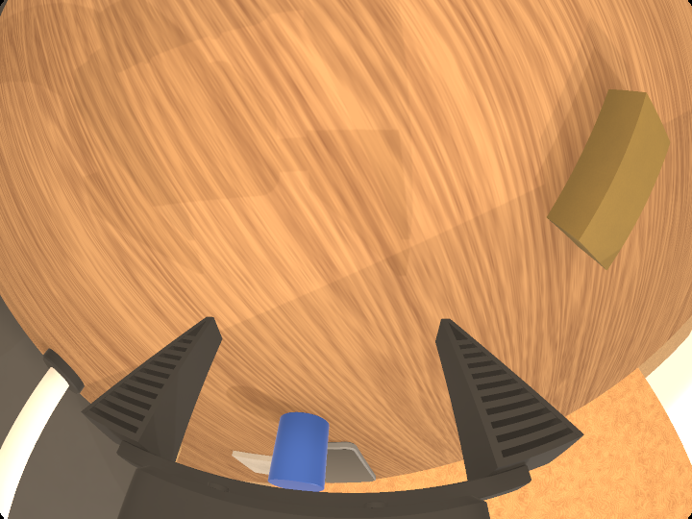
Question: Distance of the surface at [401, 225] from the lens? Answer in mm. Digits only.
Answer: 109

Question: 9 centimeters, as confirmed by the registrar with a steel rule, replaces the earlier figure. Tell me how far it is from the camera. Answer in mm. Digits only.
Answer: 90

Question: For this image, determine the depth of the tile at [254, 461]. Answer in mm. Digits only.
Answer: 215

